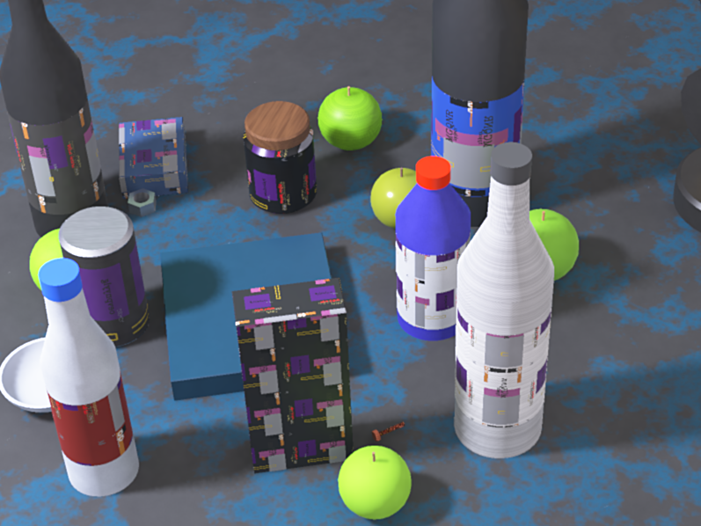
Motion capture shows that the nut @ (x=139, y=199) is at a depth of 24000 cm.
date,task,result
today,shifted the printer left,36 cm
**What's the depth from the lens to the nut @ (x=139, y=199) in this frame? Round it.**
Roughly 153 cm. The 24000 cm figure must have the wrong number or unit.

